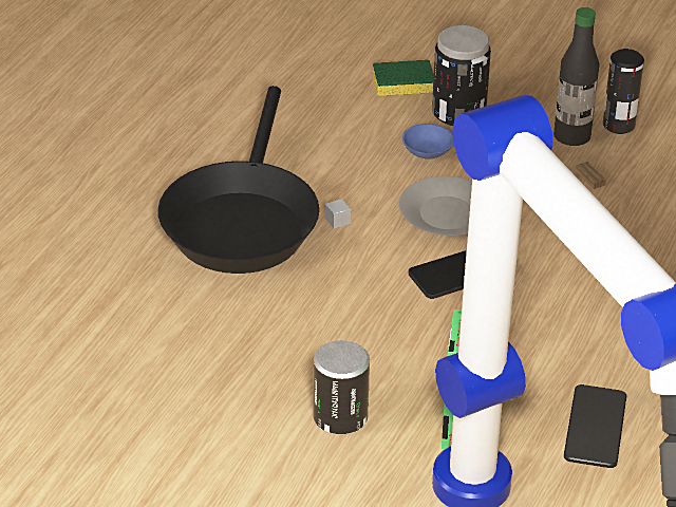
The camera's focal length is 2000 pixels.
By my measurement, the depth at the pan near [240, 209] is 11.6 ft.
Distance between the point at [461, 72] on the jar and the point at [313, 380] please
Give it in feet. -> Approx. 2.5 ft.
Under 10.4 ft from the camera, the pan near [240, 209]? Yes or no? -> No.
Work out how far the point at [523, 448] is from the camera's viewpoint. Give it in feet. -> Approx. 10.1 ft.
